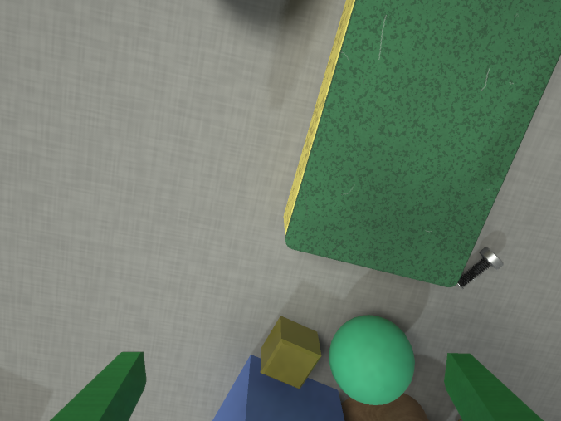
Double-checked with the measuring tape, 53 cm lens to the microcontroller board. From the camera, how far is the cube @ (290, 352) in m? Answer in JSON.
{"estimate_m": 0.182}
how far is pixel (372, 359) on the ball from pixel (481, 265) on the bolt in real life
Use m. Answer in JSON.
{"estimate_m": 0.071}
